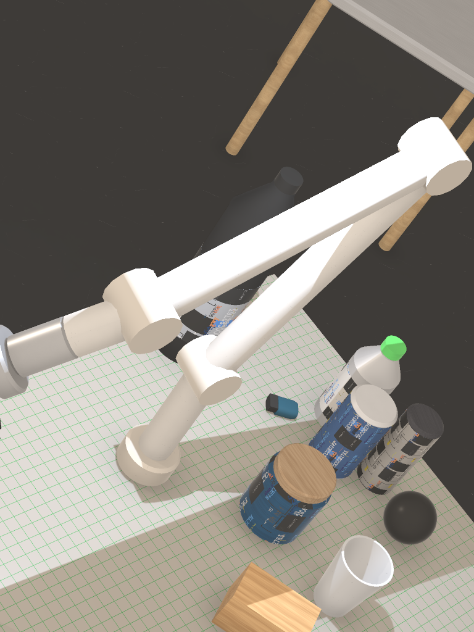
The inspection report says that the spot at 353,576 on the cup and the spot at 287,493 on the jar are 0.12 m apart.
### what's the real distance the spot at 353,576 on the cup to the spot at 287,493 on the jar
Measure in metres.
0.12 m

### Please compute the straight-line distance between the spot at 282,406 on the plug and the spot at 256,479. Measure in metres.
~0.17 m

